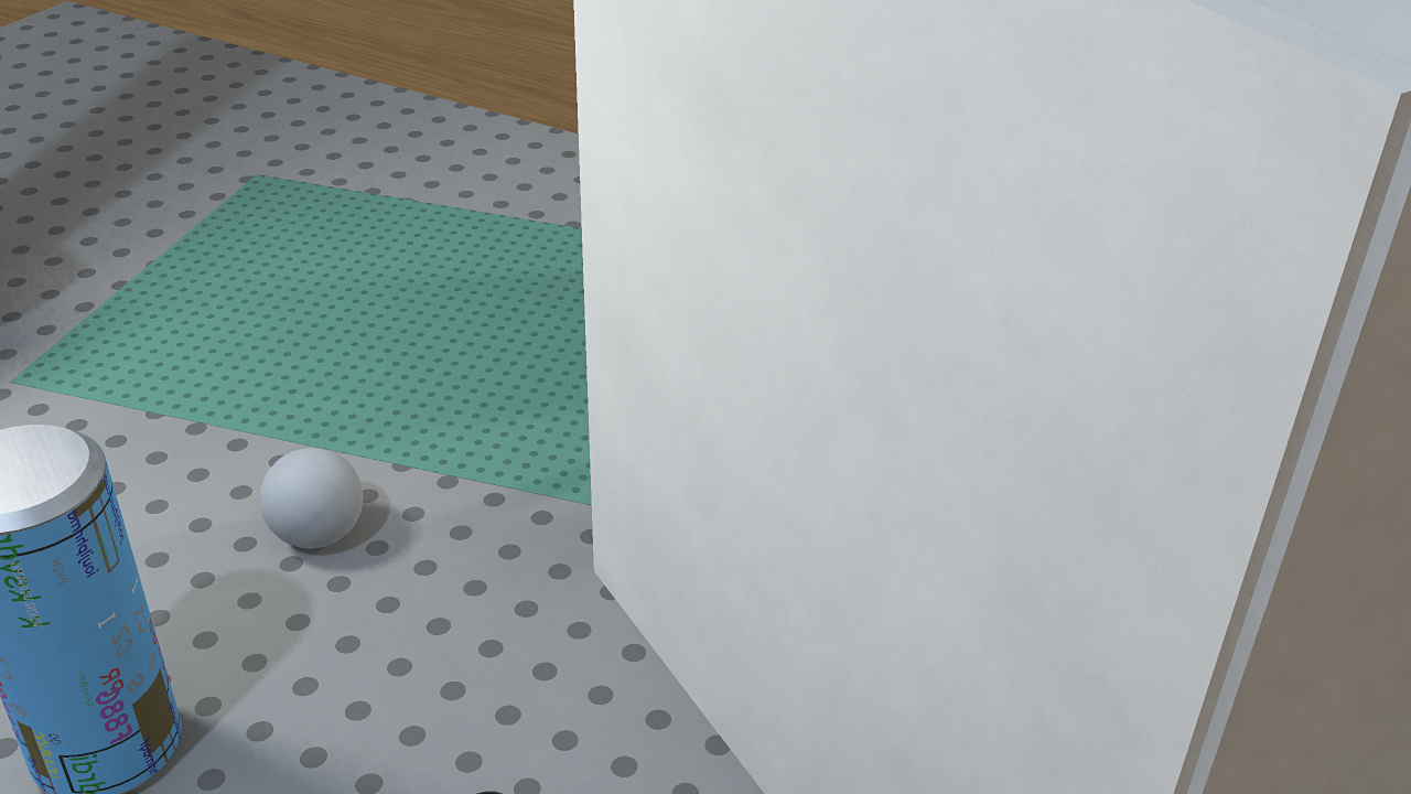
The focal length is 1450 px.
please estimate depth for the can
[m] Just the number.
0.465
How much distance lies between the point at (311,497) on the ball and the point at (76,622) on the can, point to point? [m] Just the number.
0.142
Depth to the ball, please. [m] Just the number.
0.598
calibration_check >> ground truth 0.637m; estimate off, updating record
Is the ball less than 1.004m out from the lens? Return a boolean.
true
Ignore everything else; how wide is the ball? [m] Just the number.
0.044
